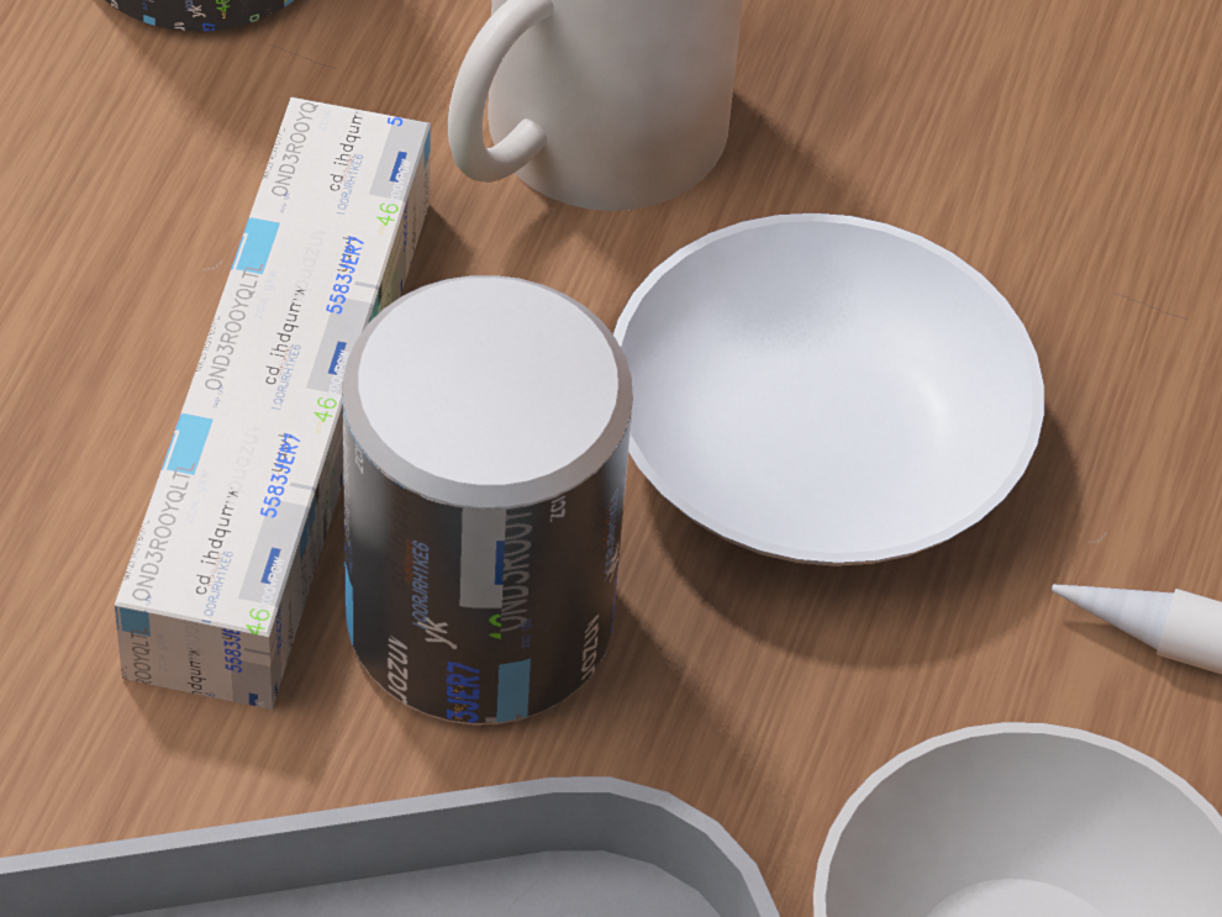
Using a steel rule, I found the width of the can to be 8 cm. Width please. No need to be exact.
You said it's 8 cm.
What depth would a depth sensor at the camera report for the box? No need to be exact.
The depth is 115 cm.
